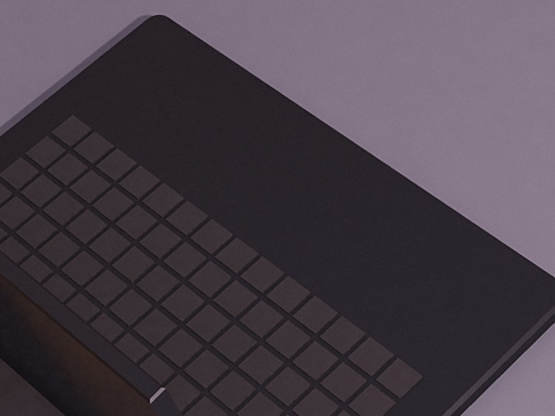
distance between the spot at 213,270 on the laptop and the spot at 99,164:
10 centimetres
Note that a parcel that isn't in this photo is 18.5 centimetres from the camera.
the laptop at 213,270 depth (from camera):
91.2 centimetres
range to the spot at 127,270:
92.1 centimetres
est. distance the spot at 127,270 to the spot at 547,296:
21.3 centimetres
